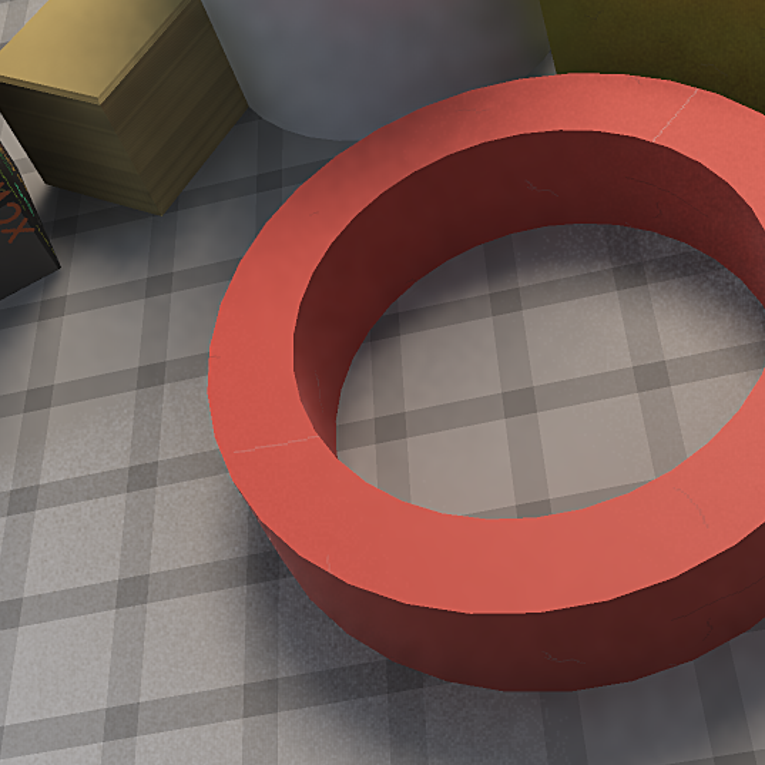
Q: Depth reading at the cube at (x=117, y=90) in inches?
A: 10.6
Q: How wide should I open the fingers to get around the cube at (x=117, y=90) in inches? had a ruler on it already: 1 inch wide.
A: 1
